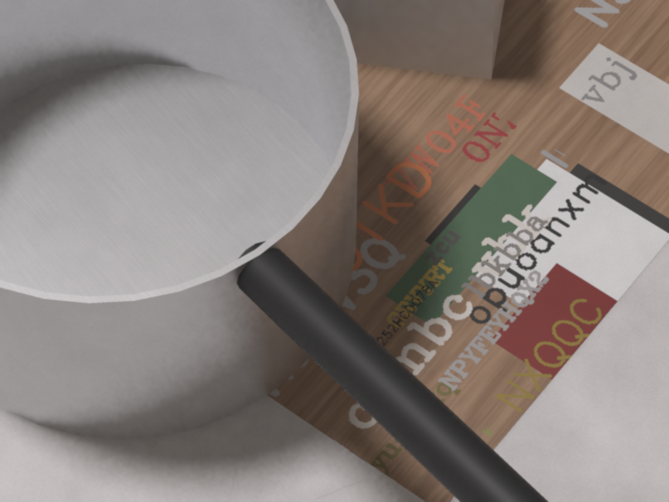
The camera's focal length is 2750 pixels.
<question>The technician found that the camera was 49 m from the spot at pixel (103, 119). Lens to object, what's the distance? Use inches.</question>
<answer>I think there's been a mix-up: it looks like 48.6 inches, not 49 m.</answer>
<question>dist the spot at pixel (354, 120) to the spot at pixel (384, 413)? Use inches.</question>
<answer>roughly 5.5 inches</answer>
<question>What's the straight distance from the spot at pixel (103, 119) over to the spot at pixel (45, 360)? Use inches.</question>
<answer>roughly 6.7 inches</answer>
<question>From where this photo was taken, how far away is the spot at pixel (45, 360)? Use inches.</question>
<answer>roughly 43.3 inches</answer>
